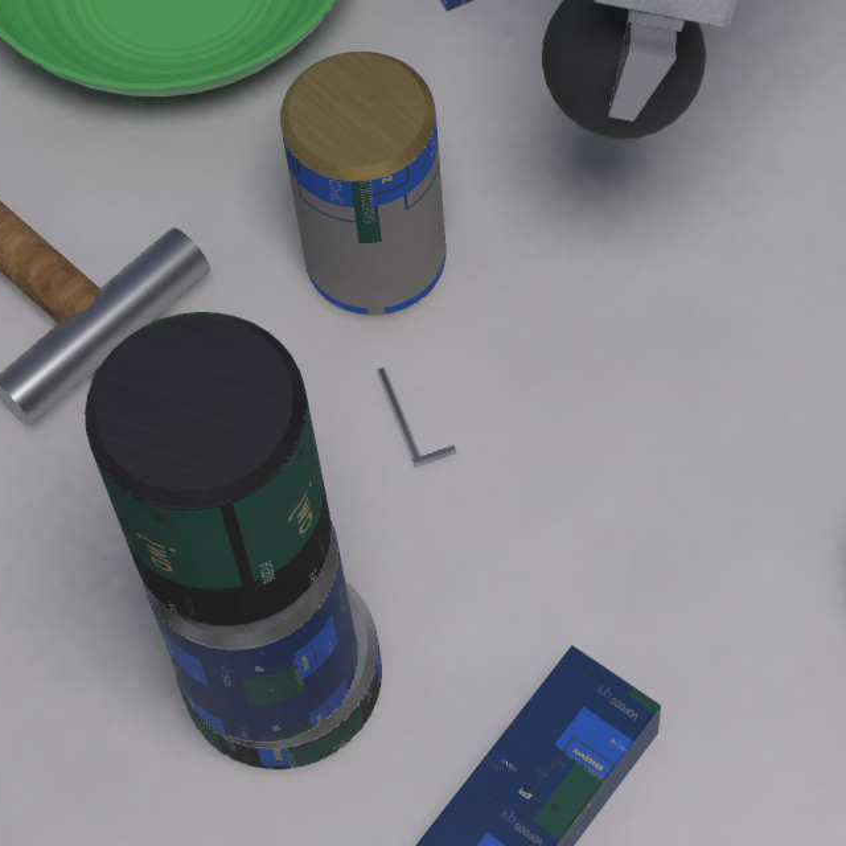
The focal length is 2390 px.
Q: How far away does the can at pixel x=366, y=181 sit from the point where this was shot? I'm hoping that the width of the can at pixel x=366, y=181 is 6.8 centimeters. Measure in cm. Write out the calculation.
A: Physical size: about 6.4 cm
Edge pixels: (293, 195), (439, 171)
Size in the image = sqrt((439 - 293)^2 + (195 - 171)^2) = 148 px
Depth = focal length * physical size / size in the image = 2390 * 6.4 / 148 = 103.4 cm
